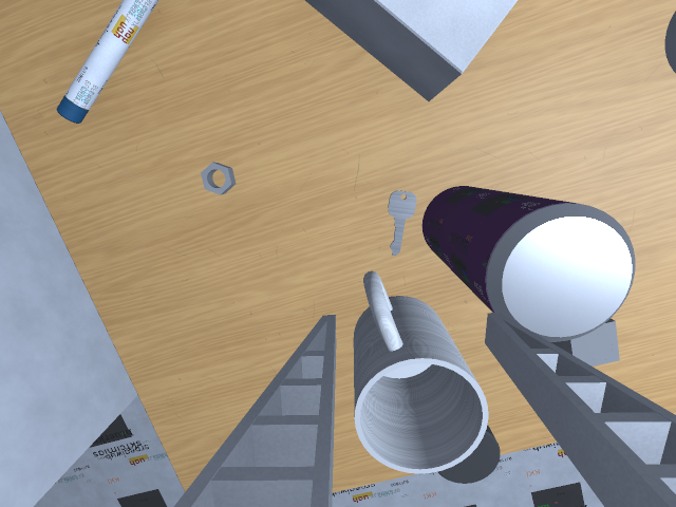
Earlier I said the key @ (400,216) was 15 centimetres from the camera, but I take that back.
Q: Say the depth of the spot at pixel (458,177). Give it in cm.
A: 25.3 centimetres
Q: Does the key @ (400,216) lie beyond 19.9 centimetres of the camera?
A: Yes
